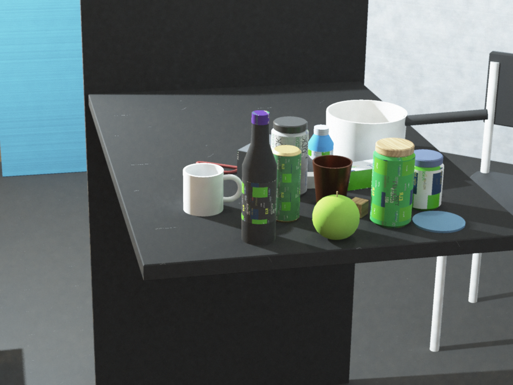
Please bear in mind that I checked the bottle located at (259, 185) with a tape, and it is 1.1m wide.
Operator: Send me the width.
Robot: 1.1m can't be right. It looks like about 0.06m.
